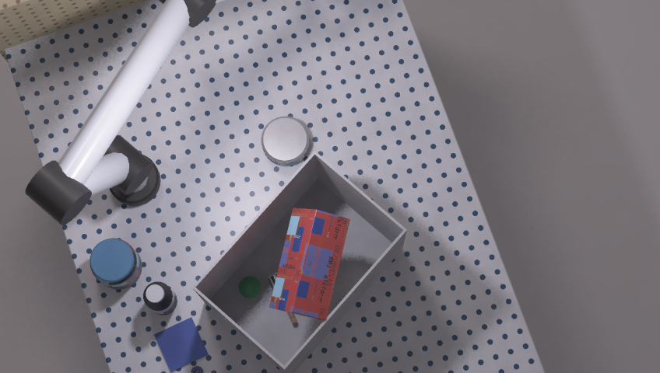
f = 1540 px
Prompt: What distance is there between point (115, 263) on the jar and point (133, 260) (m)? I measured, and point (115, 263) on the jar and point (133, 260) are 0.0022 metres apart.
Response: That 0.0022 metres doesn't fit this picture. I'd estimate 0.03 metres.

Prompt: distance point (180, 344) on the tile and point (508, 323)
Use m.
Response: around 0.57 metres

